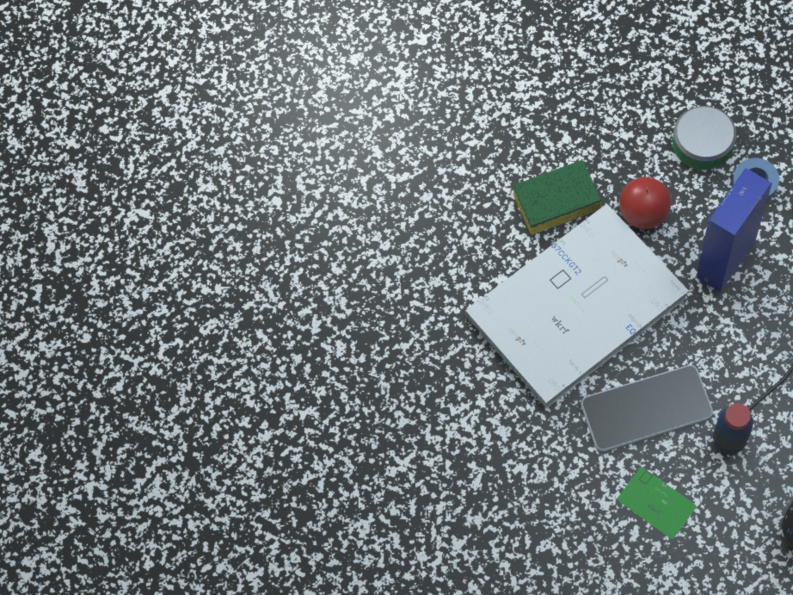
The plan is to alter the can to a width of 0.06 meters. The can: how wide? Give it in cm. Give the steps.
Depth ≈ 205.4 cm
Edge pixels: (673, 138), (735, 138)
Span in pixels = 735 - 673 = 62 px
Focal length ≈ 1520 px
True span = depth · span in pixels / focal length = 205.4 · 62 / 1520 = 8.4 cm
